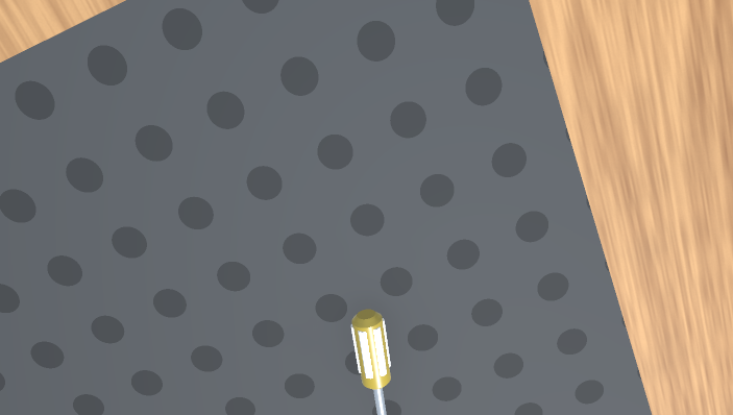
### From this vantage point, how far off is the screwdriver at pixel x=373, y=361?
0.234m

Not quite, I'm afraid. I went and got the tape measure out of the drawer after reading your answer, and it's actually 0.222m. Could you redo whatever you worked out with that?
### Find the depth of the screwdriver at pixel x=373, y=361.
0.222m

